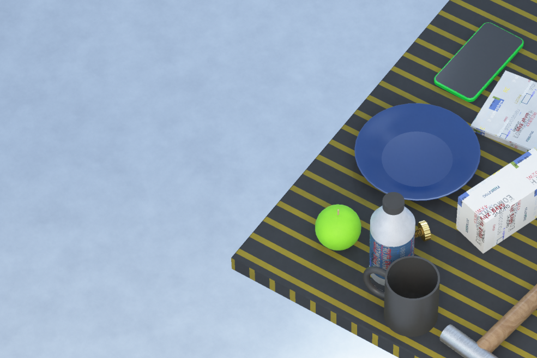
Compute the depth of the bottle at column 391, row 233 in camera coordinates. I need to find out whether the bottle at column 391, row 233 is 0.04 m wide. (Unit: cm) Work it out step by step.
Real size ≈ 6.0 cm
Opposite edges: (370, 230), (414, 232)
Size in pixels = √((414 − 370)² + (232 − 230)²) = 44 px
Focal length ≈ 2300 px
Distance from the camera = focal length × real size ÷ size in pixels = 2300 × 6.0 ÷ 44 = 313.6 cm
